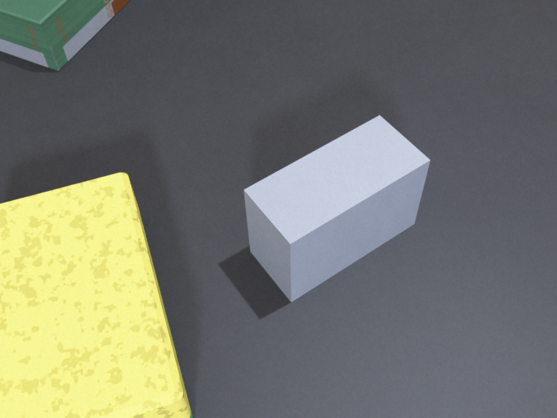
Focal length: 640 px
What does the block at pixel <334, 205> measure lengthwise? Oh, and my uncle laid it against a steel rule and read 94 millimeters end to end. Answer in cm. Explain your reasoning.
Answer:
Physical span = 9.4 cm (given)
No estimate is needed, so the answer is 9.4 cm.
